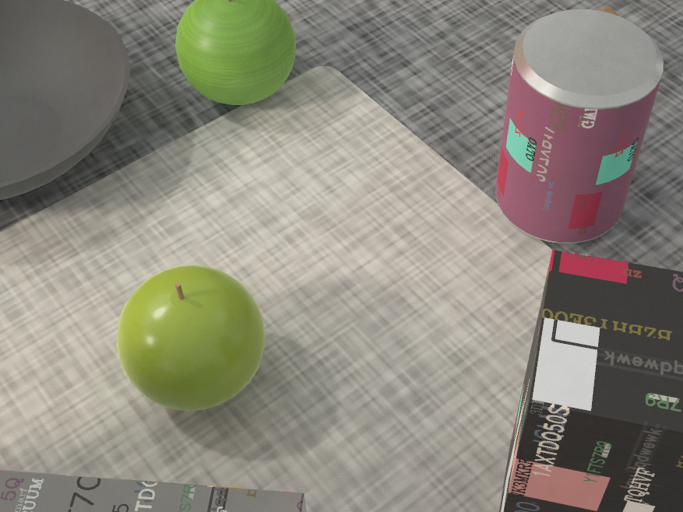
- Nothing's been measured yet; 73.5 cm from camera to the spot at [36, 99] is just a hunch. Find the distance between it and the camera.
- about 63.1 cm
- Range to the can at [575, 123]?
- about 47.5 cm
